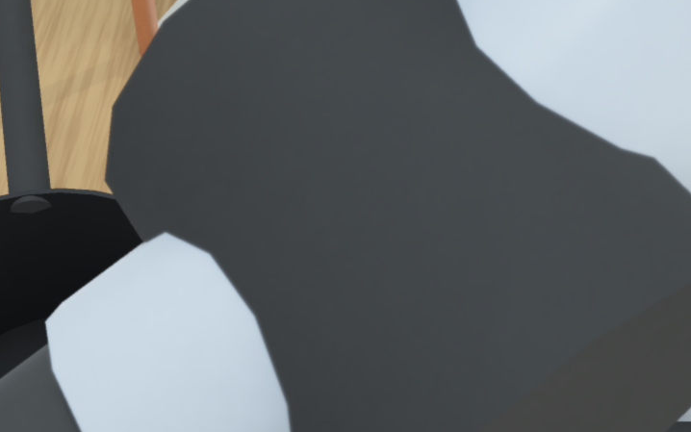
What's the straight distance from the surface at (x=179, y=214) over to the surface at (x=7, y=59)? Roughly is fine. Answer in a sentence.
The surface at (x=179, y=214) and the surface at (x=7, y=59) are 43 cm apart.
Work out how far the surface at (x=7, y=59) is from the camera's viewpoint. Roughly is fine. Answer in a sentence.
The range from the camera to the surface at (x=7, y=59) is 62 cm.
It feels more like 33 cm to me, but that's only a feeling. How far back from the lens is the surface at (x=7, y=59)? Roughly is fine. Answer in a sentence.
The distance between the lens and the surface at (x=7, y=59) is 62 cm.
